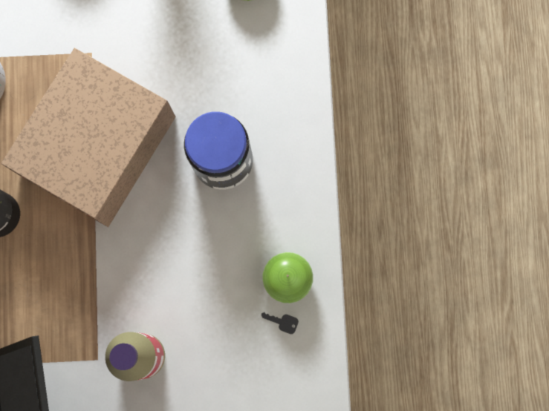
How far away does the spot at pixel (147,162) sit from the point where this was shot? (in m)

1.36 m

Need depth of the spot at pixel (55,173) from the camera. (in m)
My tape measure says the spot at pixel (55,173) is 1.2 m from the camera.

1.2 m

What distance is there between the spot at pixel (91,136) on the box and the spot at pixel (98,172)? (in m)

0.04 m

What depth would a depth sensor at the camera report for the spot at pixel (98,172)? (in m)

1.2 m

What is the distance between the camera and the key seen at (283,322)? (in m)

1.25 m

